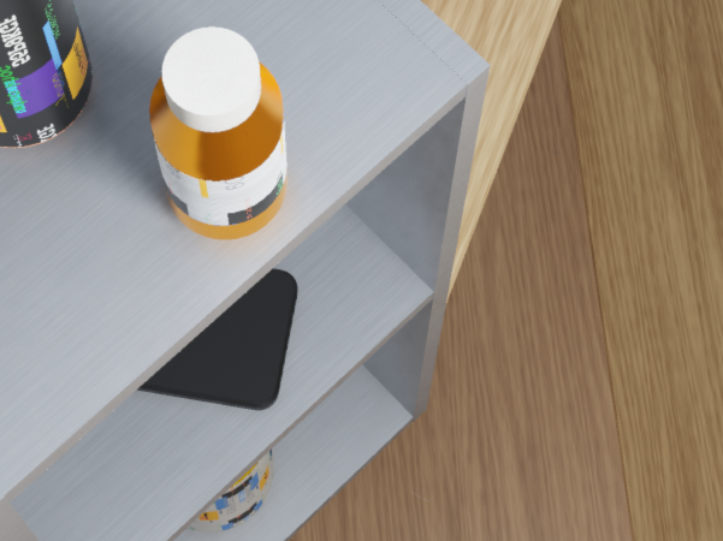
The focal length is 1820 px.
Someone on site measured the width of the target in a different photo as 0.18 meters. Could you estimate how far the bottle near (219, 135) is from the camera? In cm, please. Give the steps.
True span ≈ 4.2 cm
Edges: (154, 139), (284, 127)
Span in the image = √((284 - 154)² + (139 - 127)²) = 131 px
Distance from the camera = focal length × true span / span in the image = 1820 × 4.2 / 131 = 58.4 cm
